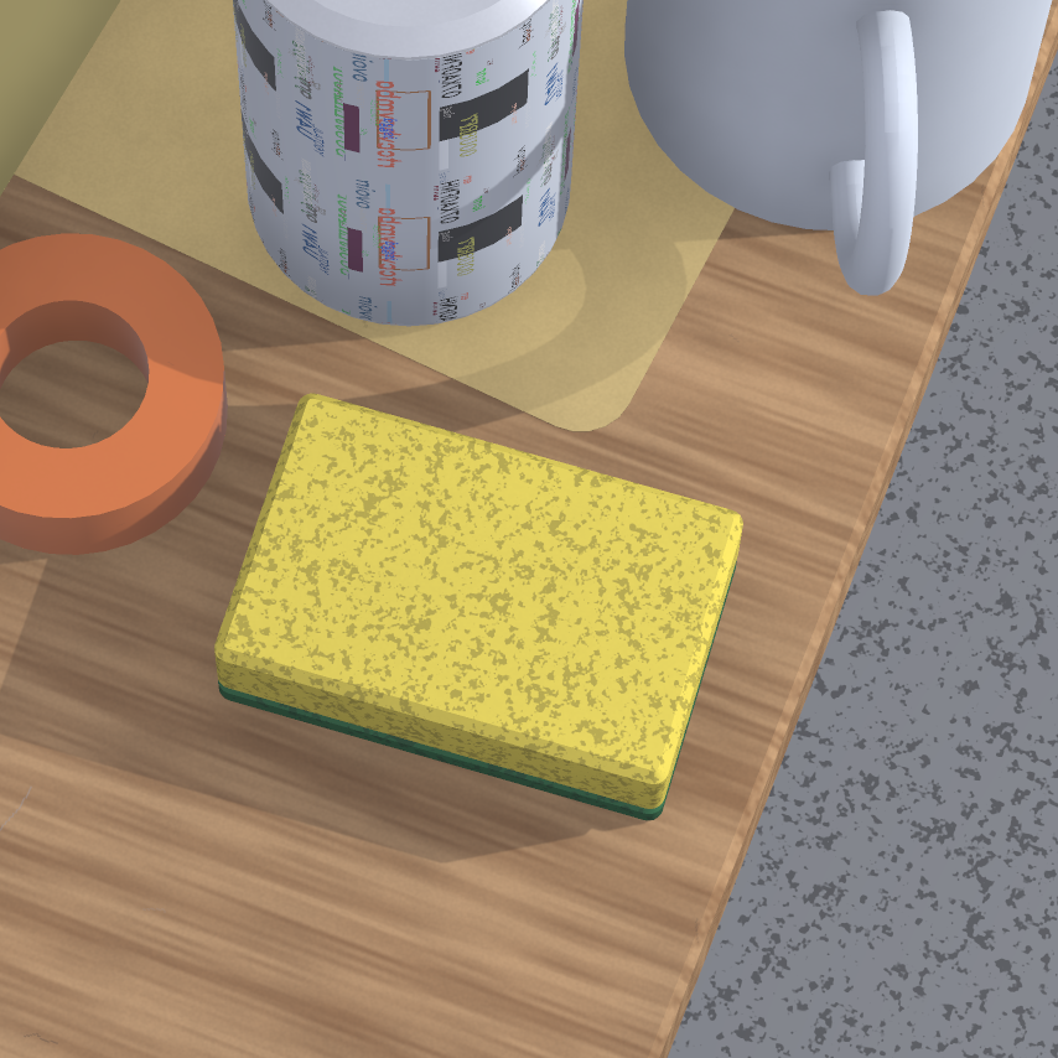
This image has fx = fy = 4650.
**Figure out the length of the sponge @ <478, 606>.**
~0.09m

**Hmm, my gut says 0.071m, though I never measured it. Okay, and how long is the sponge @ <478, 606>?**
~0.09m

